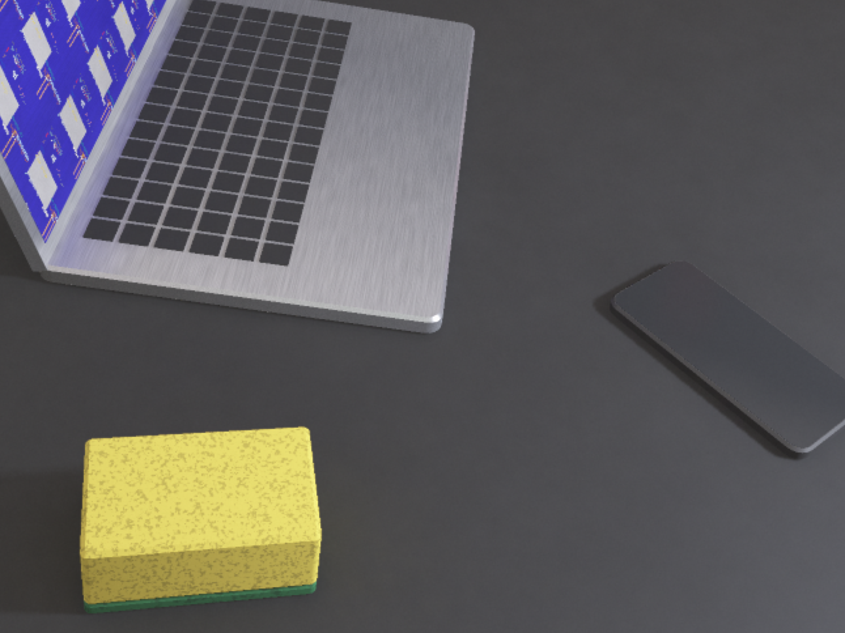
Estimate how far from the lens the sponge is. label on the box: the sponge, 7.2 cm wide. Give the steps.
True span = 7.2 cm (as stated)
Opposite edges: (81, 527), (317, 507)
Span in pixels = sqrt((317 - 81)^2 + (527 - 507)^2) = 237 px
Focal length: about 1290 px
Depth = focal length * true span / span in pixels = 1290 * 7.2 / 237 = 39.2 cm
